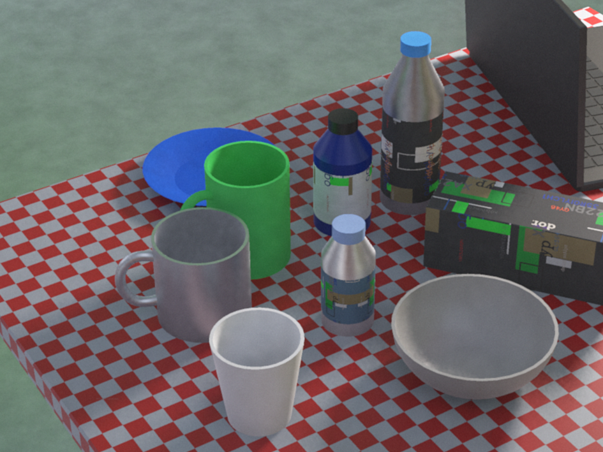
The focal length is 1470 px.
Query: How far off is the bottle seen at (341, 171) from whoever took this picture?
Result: Approximately 1.46 m
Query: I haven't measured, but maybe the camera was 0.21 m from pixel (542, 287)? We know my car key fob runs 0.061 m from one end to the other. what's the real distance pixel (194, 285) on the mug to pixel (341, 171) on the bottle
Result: Approximately 0.21 m
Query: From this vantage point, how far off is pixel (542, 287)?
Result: Approximately 1.42 m
